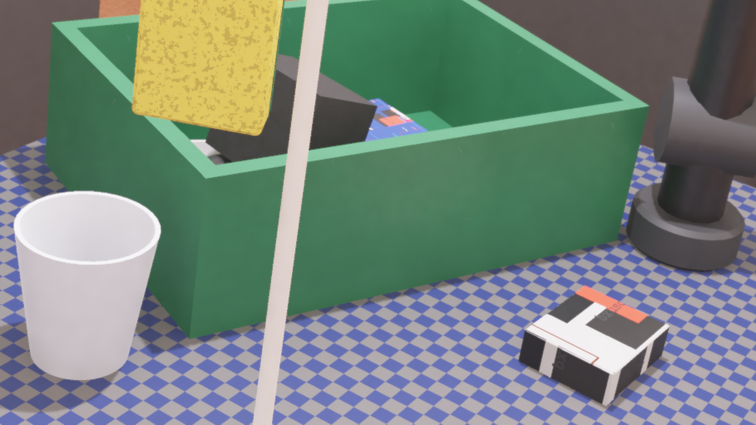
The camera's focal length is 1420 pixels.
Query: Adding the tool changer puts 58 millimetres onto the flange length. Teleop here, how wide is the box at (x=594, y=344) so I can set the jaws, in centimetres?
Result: 7.7 cm.
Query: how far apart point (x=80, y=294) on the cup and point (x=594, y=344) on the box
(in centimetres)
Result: 34.1 cm.
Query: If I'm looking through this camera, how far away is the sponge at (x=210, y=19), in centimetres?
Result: 58.9 cm.
